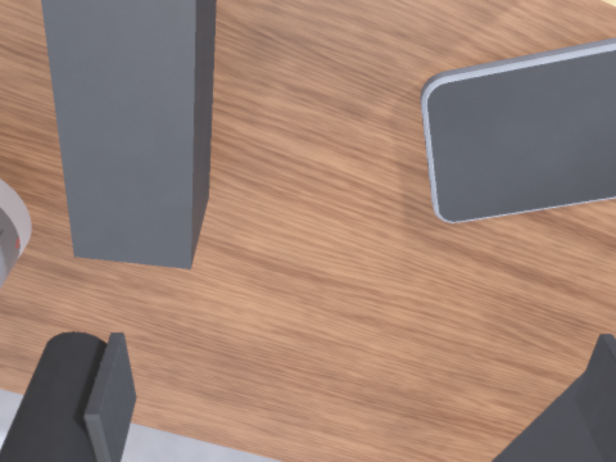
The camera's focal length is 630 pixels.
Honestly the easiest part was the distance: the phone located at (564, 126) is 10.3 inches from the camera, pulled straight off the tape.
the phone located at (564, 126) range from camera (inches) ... 10.3
